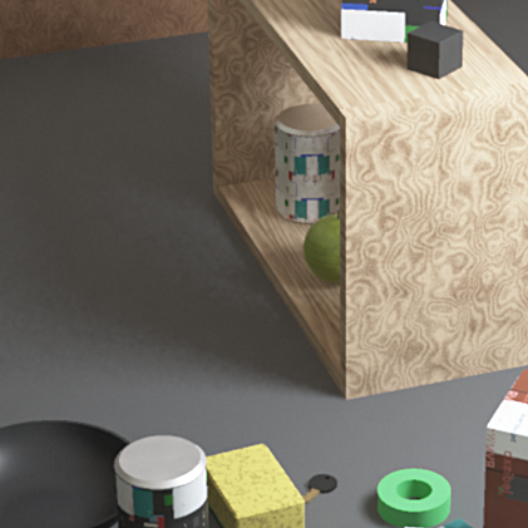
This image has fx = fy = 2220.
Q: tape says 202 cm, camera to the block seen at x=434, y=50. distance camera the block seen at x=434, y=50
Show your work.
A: Distance from the camera = 202.0 cm (from the question)
So the depth is 202.0 cm.
